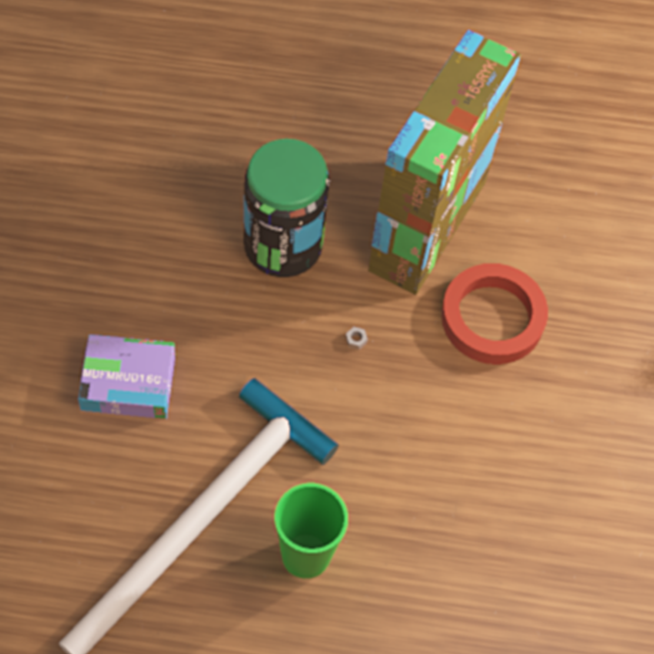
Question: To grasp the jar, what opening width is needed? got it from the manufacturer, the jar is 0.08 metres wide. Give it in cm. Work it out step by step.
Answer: True size: about 8.0 cm, as given
Answer: 8.0 cm
